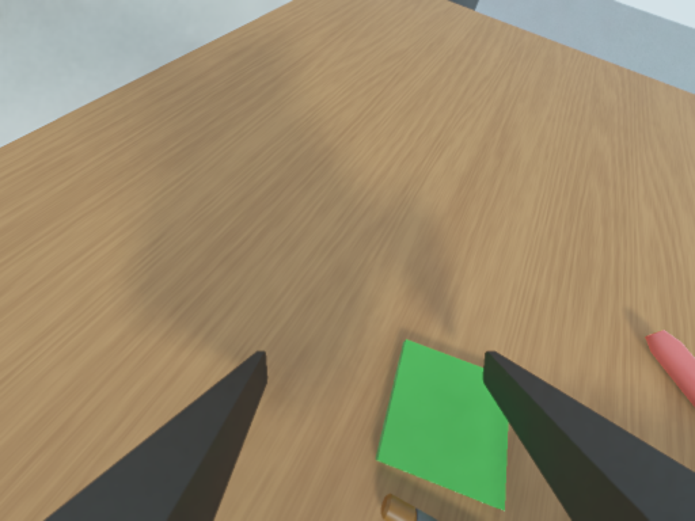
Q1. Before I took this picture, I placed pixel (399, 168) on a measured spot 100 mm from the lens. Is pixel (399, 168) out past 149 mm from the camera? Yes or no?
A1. no

